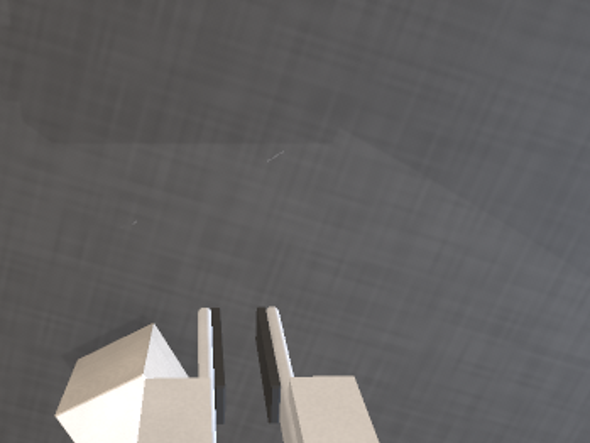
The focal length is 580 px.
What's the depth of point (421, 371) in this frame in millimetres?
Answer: 357 millimetres
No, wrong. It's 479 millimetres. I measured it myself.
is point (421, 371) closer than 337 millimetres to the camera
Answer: no
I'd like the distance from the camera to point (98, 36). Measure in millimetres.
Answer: 364 millimetres
